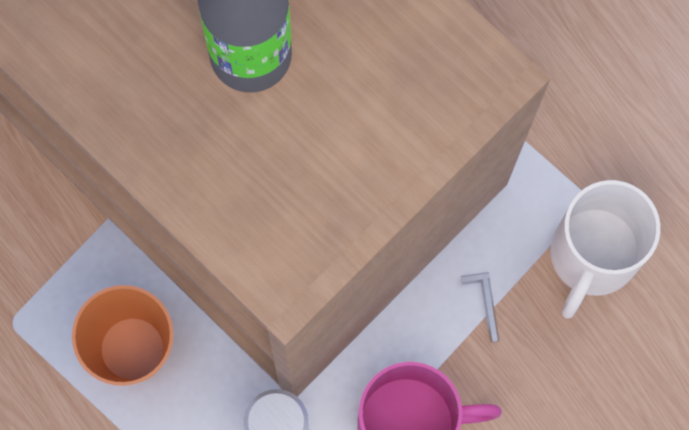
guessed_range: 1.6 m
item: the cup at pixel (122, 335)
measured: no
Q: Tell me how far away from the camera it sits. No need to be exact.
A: About 1.7 m.
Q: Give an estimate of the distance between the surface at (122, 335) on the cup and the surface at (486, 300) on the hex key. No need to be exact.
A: The distance is about 0.3 m.
